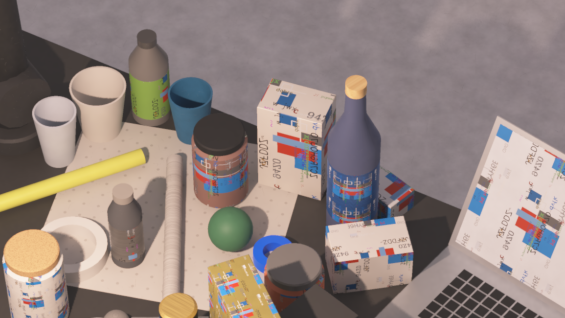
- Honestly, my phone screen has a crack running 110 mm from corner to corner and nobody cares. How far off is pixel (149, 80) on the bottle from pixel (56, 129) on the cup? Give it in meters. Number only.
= 0.17
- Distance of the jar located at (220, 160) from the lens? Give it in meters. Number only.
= 3.17
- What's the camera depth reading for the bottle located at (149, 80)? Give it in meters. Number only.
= 3.29
